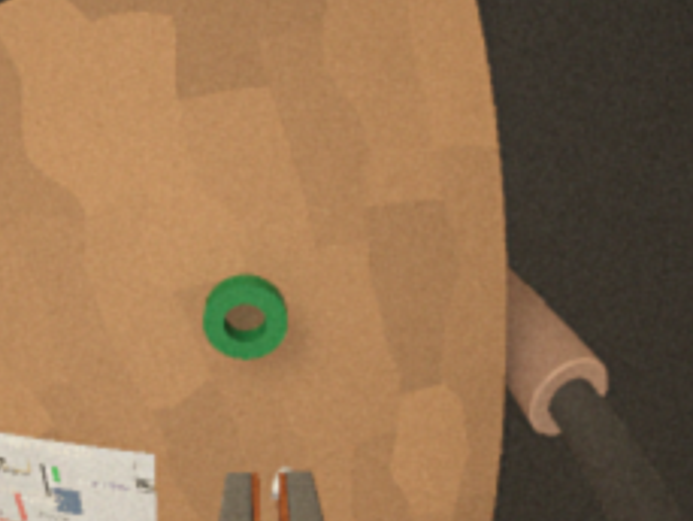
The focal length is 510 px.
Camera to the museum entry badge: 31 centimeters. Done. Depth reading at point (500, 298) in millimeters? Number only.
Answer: 412
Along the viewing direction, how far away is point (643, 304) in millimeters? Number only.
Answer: 1606
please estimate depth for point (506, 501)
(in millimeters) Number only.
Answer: 1894
